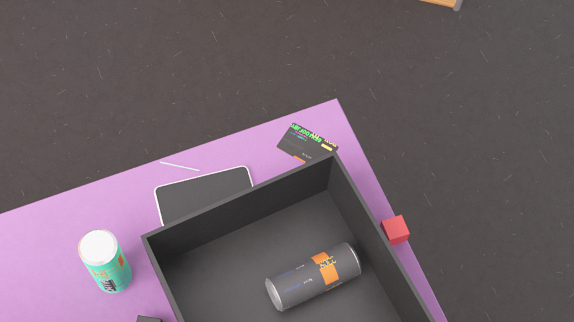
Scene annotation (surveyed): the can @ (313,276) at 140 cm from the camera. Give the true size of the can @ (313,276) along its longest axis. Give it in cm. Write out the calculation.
Depth = 140.0 cm (your figure)
Endpoints: (270, 296), (357, 256)
Apparent span = √((357 − 270)² + (296 − 256)²) = 96 px
Focal length ≈ 780 px
Physical span = depth × apparent span ÷ focal length = 140.0 × 96 ÷ 780 = 17.2 cm
